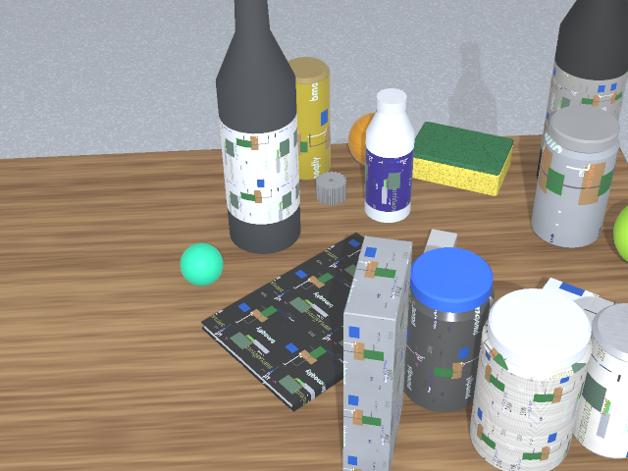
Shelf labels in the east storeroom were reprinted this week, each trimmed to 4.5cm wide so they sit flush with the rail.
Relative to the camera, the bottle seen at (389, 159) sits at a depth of 101.3cm.
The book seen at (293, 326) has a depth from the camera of 93.5cm.
